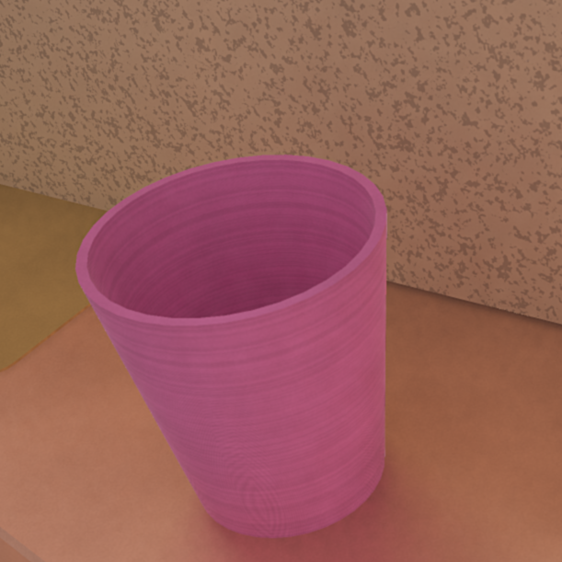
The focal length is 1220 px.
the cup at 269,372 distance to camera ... 0.31 metres
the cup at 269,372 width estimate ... 0.075 metres
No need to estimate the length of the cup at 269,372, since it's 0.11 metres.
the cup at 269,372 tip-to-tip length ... 0.11 metres
